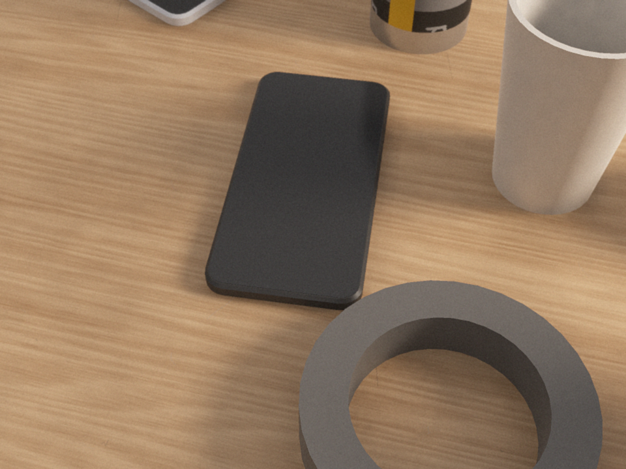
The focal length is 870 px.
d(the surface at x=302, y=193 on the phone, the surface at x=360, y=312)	8.4 cm
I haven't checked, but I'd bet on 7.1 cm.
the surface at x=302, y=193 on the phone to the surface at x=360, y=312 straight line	8.4 cm
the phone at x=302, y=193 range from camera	41.4 cm
